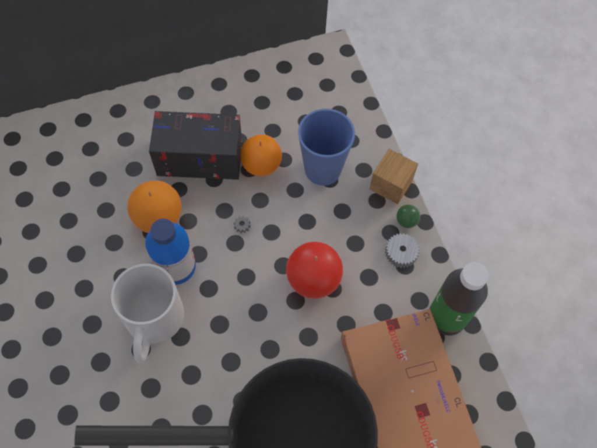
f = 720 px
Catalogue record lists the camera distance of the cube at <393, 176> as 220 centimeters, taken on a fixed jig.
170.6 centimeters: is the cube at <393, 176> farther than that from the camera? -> Yes
